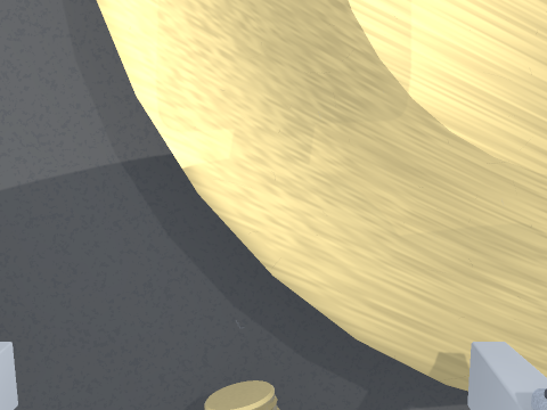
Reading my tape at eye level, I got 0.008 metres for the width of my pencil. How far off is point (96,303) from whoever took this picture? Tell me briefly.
It's 0.138 metres away.
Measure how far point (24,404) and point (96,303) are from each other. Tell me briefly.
Close to 0.029 metres.
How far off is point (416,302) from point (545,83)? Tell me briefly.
~0.068 metres
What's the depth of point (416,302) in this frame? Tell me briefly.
It's about 0.127 metres away.
